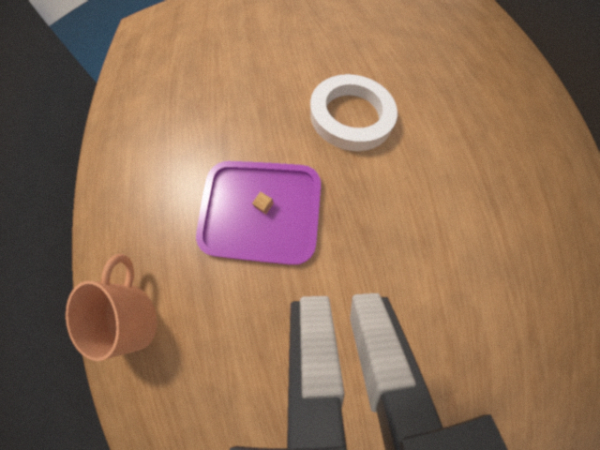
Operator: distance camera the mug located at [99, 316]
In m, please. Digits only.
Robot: 0.272
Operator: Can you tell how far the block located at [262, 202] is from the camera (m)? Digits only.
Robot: 0.299
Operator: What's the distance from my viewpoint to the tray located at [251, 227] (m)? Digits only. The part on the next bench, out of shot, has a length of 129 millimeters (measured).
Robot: 0.31
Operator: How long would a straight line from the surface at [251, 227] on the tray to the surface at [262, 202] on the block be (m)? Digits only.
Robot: 0.033
